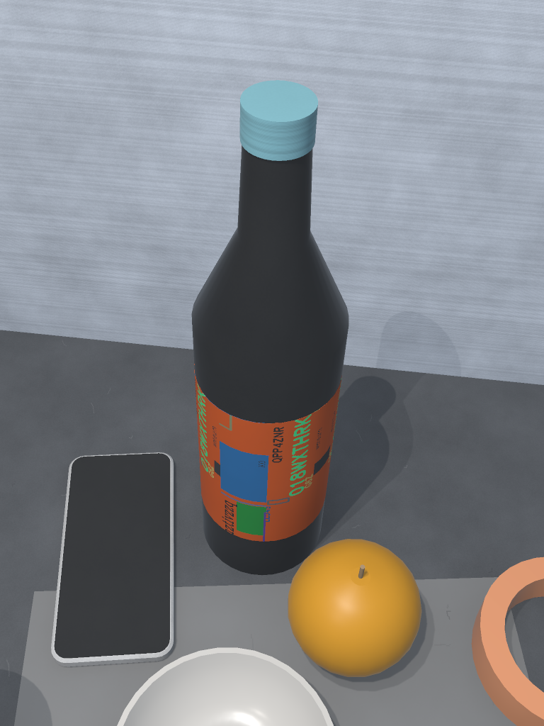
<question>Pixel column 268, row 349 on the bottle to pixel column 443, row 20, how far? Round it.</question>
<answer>Approximately 0.26 metres</answer>
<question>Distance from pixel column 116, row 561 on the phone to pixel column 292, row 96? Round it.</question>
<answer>Approximately 0.31 metres</answer>
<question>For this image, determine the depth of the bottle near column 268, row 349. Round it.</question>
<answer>Approximately 0.38 metres</answer>
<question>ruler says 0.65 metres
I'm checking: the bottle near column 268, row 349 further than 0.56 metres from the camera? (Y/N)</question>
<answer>Y</answer>
